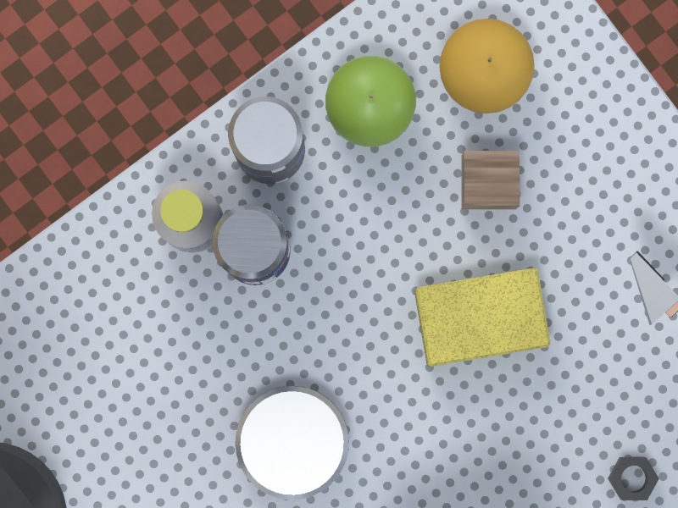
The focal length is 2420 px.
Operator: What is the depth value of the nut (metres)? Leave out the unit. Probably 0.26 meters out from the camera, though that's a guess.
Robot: 1.82
